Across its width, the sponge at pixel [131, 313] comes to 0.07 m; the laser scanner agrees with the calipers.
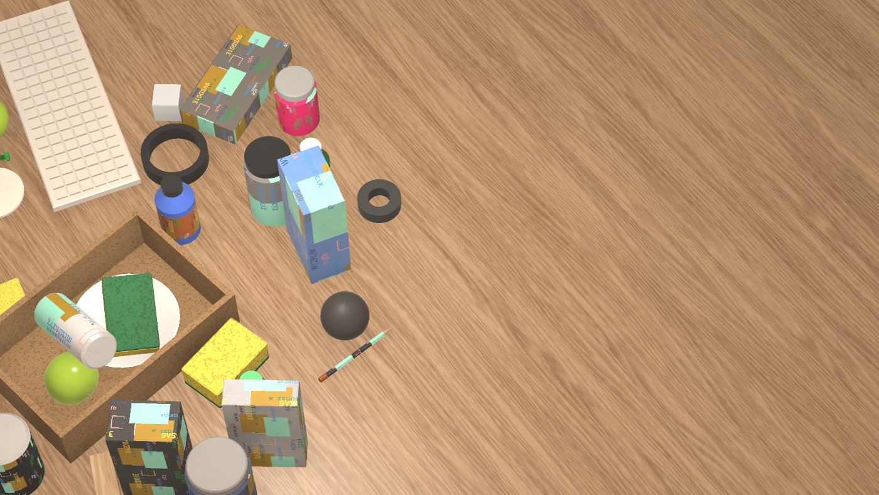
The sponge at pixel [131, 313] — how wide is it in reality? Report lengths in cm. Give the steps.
True size ≈ 7.0 cm (your figure)
There's nothing to calculate: the width is 7.0 cm.
